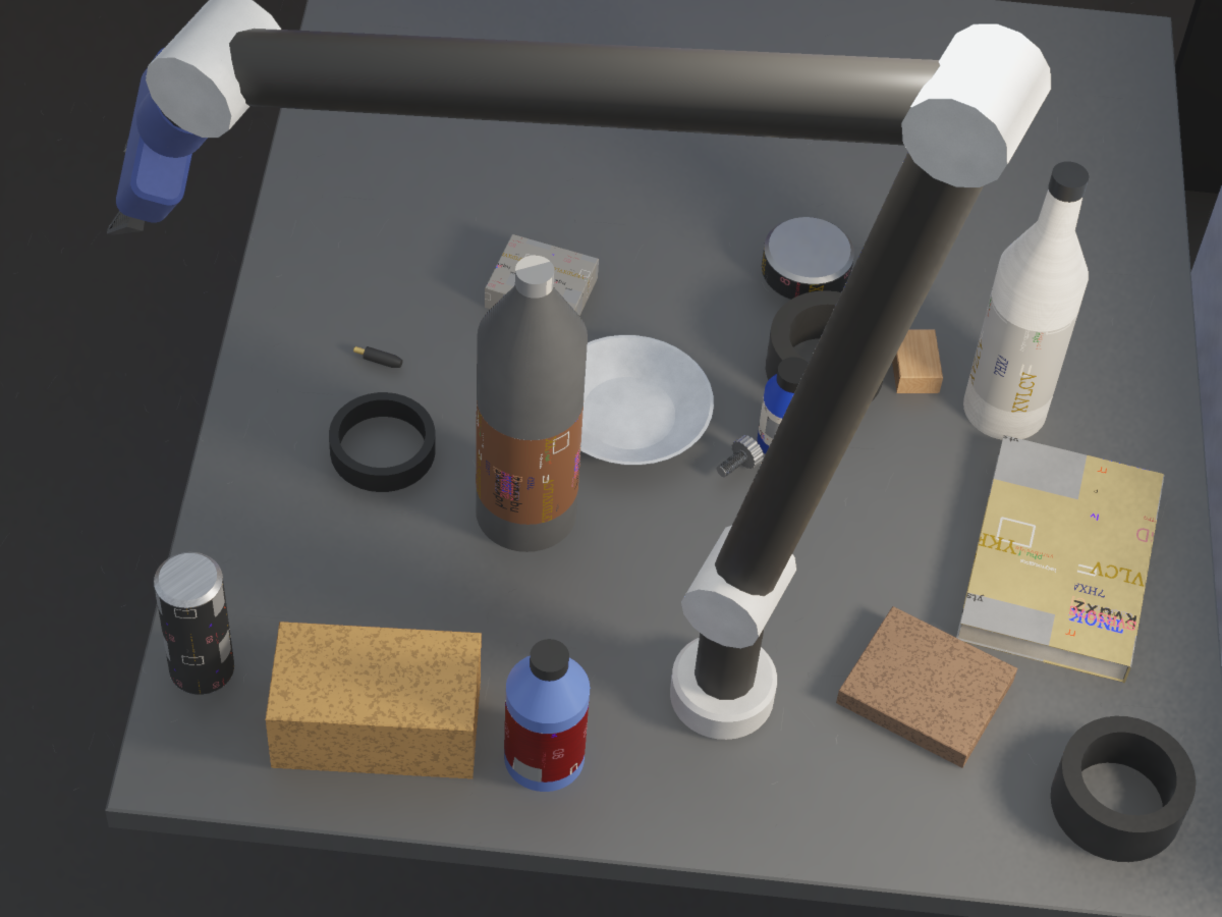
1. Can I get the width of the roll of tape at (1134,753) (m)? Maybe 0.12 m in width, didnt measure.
Approximately 0.11 m
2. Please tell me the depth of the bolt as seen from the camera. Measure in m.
Approximately 2.13 m
